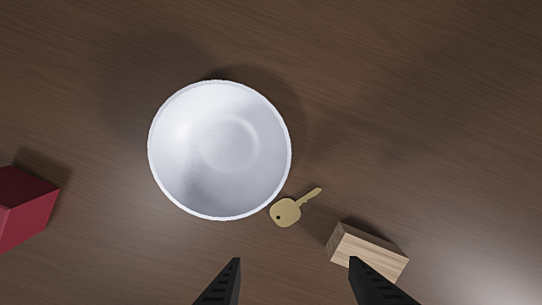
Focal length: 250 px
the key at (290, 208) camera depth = 23 centimetres.
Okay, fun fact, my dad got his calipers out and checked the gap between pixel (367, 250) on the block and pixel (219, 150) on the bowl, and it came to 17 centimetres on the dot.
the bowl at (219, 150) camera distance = 24 centimetres.
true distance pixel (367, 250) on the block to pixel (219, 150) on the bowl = 17 centimetres.
